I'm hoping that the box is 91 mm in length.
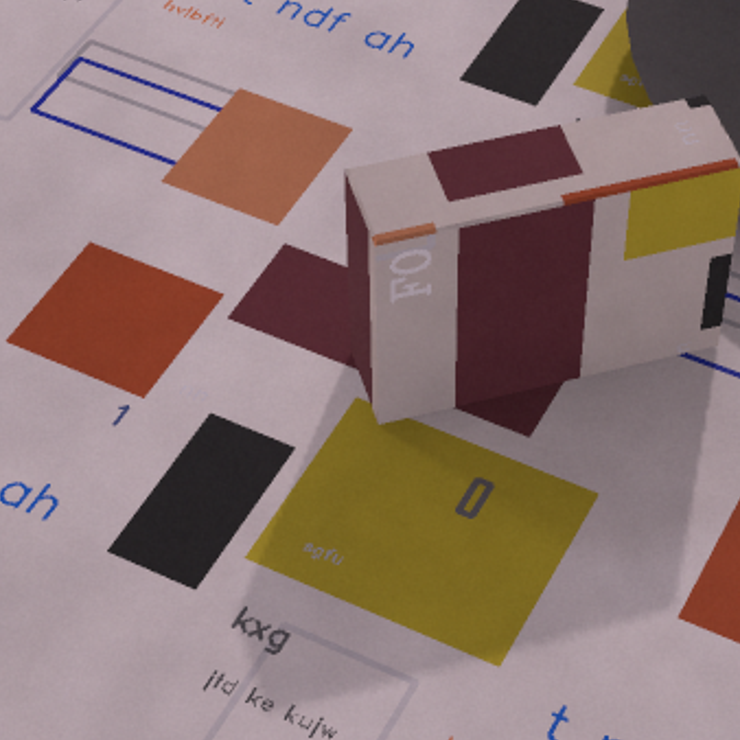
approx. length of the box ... 93 mm
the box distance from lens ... 507 mm
